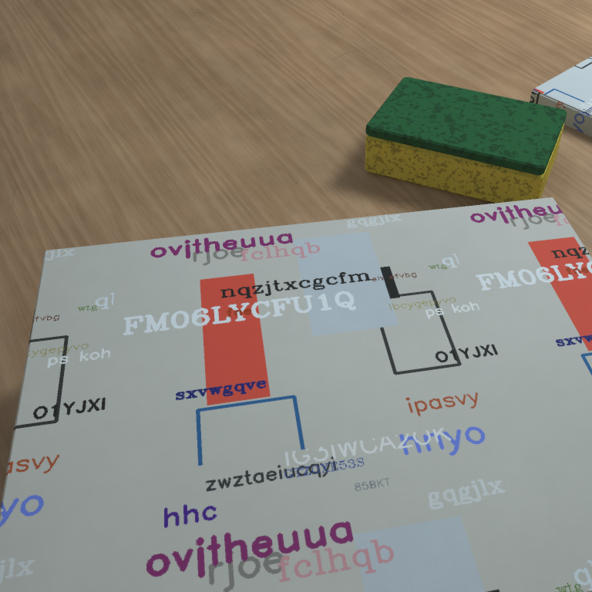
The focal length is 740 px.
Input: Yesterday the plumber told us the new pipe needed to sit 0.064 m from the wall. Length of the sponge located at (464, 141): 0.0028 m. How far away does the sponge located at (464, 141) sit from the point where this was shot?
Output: 0.4 m
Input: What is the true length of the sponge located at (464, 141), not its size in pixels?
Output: 0.0028 m can't be right. It looks like about 0.103 m.
